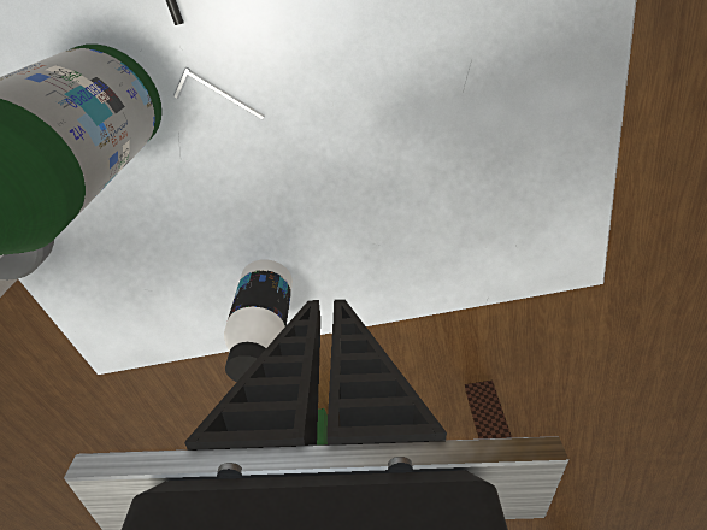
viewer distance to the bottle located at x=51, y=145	196 mm
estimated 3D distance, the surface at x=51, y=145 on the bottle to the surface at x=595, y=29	315 mm
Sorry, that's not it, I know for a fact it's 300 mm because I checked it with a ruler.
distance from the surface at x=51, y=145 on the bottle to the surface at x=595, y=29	300 mm
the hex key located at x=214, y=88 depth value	285 mm
